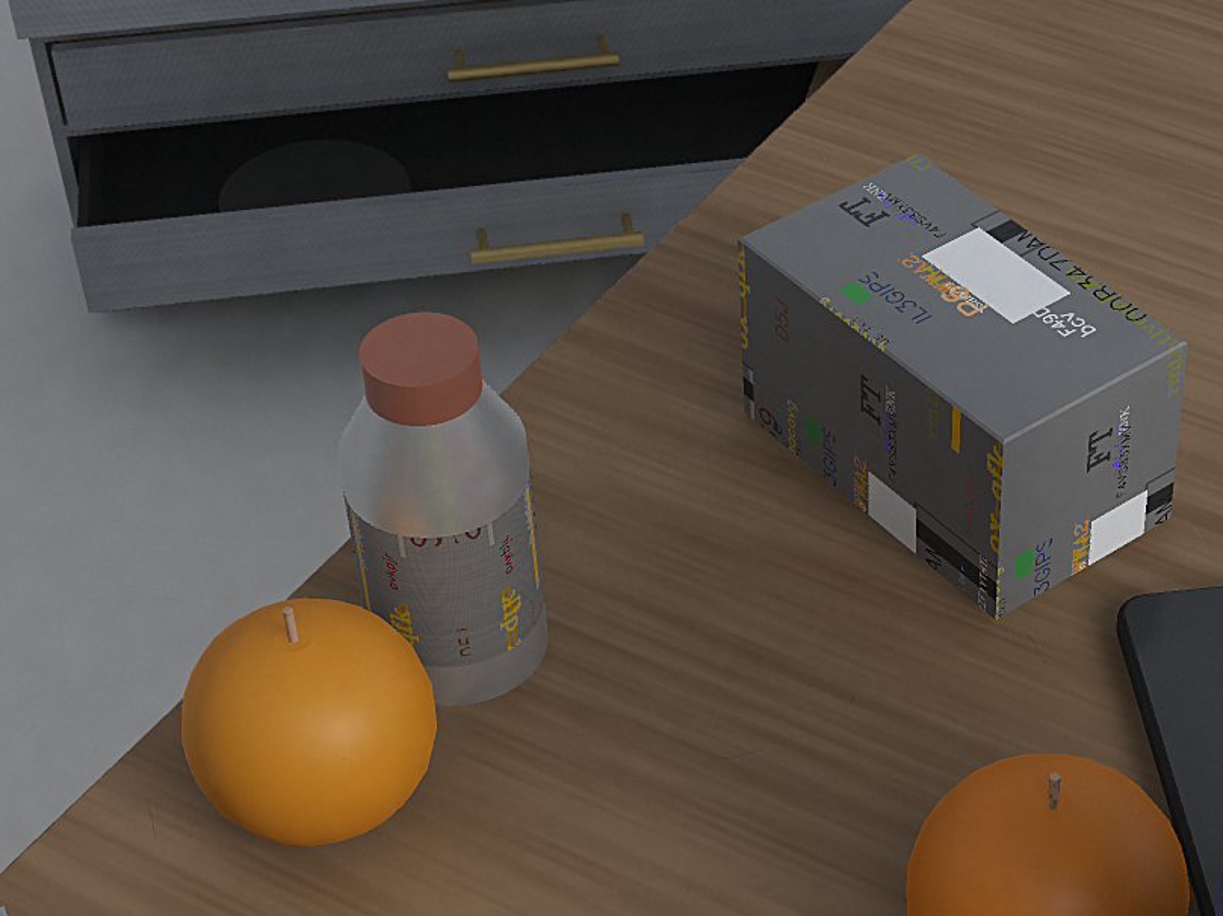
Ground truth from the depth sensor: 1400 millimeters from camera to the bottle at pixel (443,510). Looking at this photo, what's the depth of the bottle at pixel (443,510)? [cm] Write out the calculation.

Depth ≈ 140.0 cm (your figure)
No estimate is needed, so the answer is 140.0 cm.
